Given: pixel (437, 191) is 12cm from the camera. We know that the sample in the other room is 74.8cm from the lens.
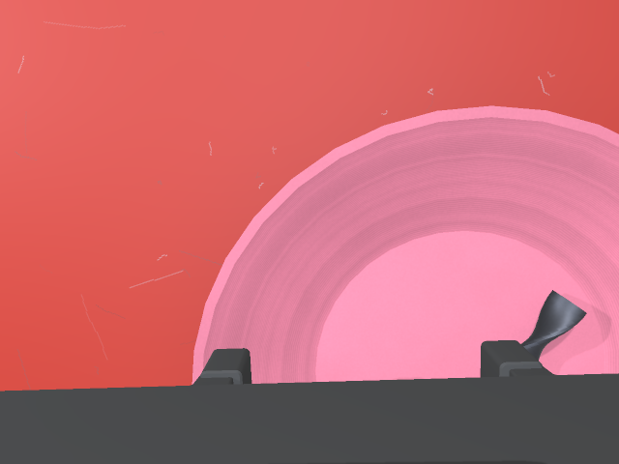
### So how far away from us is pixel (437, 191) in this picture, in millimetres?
120

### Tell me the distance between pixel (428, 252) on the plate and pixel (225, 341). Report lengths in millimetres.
56

